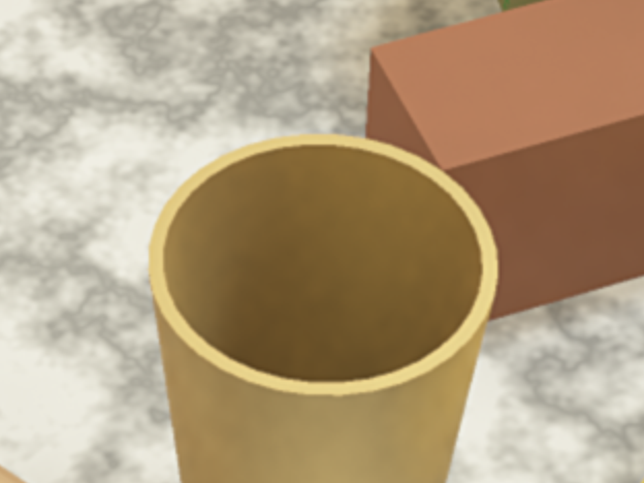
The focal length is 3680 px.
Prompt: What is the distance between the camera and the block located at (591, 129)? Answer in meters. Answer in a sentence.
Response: The camera sees the block located at (591, 129) at a depth of 0.847 m.

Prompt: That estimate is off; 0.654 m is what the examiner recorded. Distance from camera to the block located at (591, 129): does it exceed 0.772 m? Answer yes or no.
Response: No.

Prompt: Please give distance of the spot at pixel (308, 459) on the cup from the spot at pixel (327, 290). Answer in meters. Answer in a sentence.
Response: Measured in 3D, the distance from the spot at pixel (308, 459) on the cup to the spot at pixel (327, 290) is 0.05 m.

